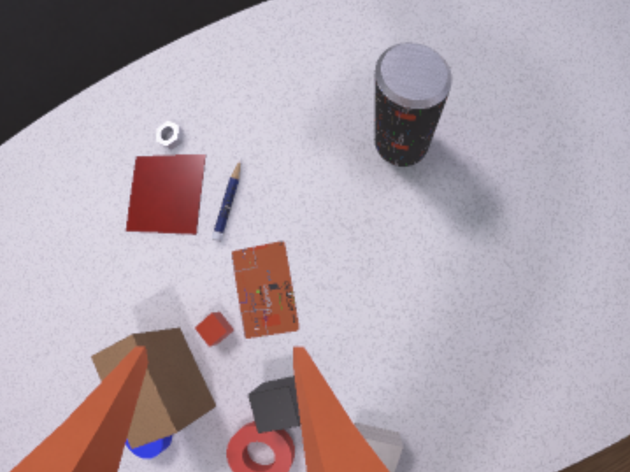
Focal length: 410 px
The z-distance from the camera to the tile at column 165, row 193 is 41.1 centimetres.
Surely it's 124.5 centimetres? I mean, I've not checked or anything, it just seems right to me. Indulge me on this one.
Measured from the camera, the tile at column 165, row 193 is 41.1 centimetres away.
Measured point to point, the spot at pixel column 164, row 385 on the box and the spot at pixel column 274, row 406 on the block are 9.3 centimetres apart.
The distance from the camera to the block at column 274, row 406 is 31.7 centimetres.
